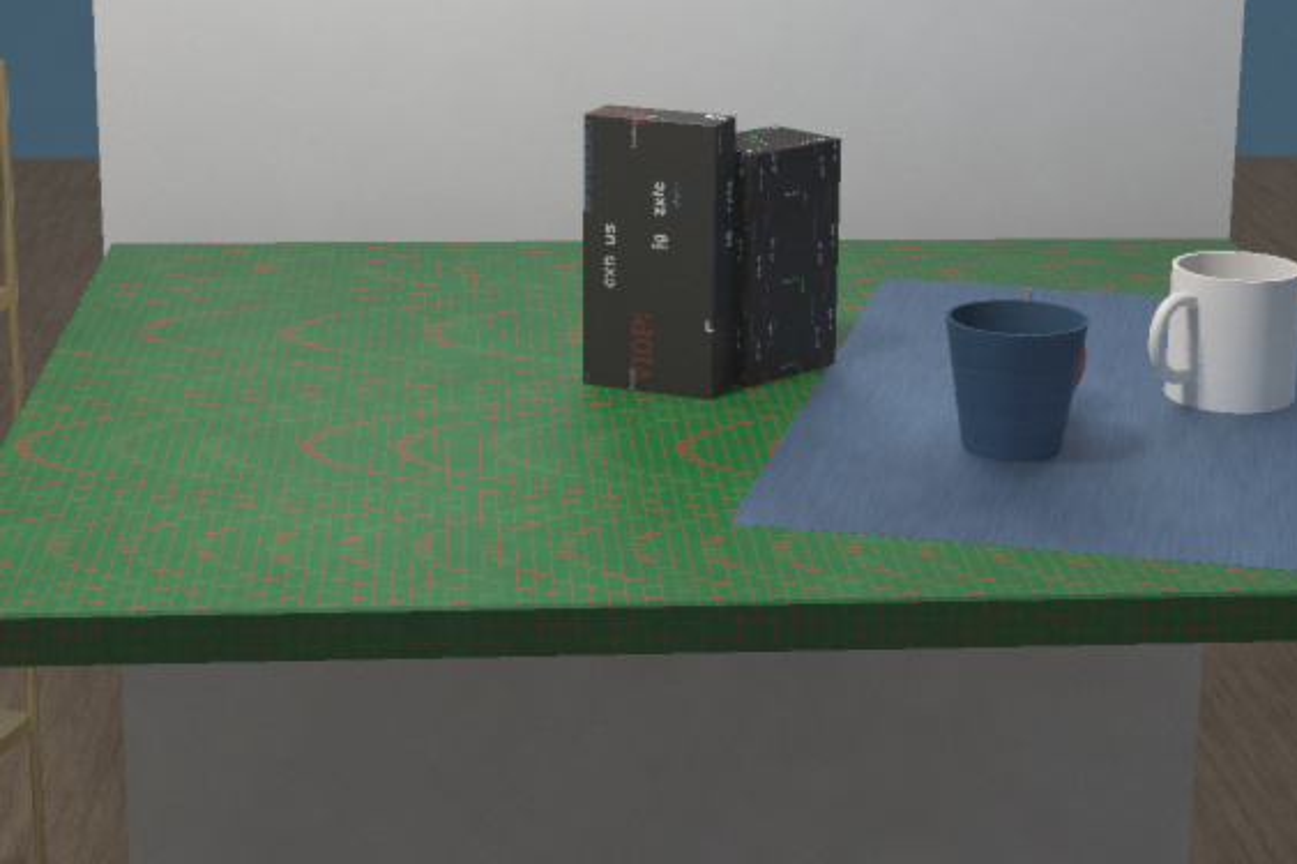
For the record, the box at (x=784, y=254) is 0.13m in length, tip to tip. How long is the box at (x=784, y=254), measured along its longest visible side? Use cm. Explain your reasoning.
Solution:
Physical size ≈ 13.0 cm (as stated)
No estimate is needed, so the answer is 13.0 cm.
